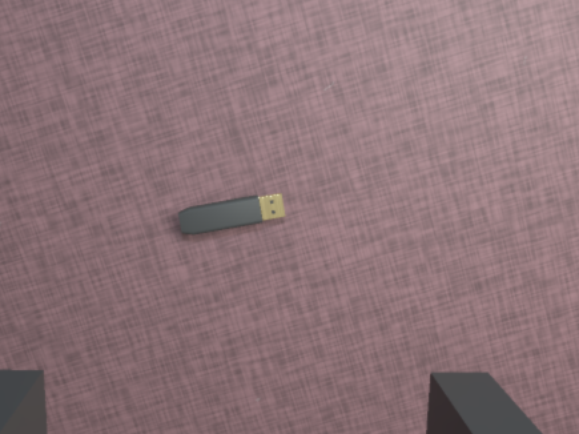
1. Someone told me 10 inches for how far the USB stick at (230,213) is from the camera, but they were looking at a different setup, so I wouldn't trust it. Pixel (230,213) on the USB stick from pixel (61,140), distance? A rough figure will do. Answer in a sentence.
Between pixel (230,213) on the USB stick and pixel (61,140), the distance is 4 inches.
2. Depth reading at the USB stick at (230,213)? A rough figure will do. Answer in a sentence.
Relative to the camera, the USB stick at (230,213) sits at a depth of 13 inches.
